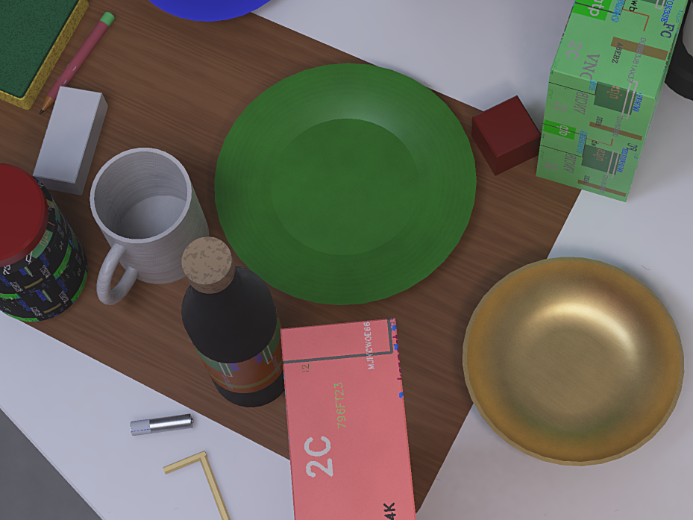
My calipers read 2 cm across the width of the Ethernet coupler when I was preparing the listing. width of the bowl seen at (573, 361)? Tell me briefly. The bowl seen at (573, 361) measures 14.8 cm across.
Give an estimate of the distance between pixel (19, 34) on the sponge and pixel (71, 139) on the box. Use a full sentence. The 3D distance between pixel (19, 34) on the sponge and pixel (71, 139) on the box comes to 10.3 cm.
